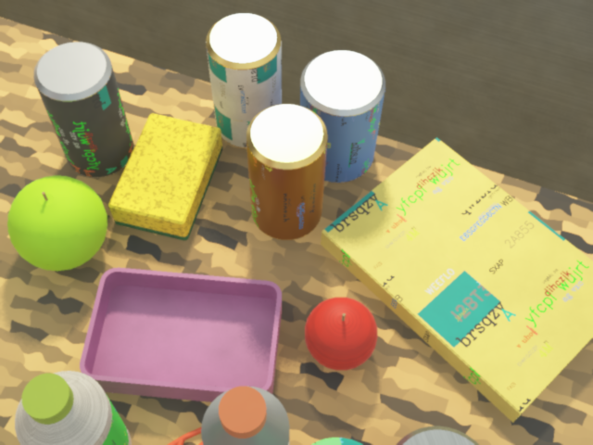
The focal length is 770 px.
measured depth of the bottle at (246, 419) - 19 inches
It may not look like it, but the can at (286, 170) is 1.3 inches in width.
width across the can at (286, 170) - 1.3 inches
